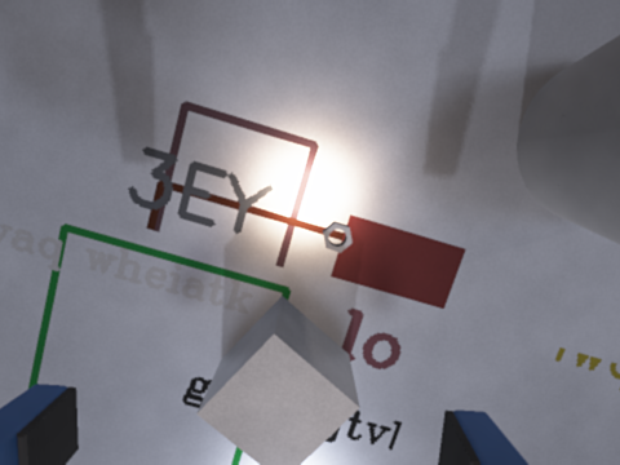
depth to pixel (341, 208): 14.8 centimeters.
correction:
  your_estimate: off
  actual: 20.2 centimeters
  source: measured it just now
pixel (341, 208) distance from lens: 20.2 centimeters.
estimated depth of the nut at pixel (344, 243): 19.8 centimeters.
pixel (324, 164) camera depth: 19.8 centimeters.
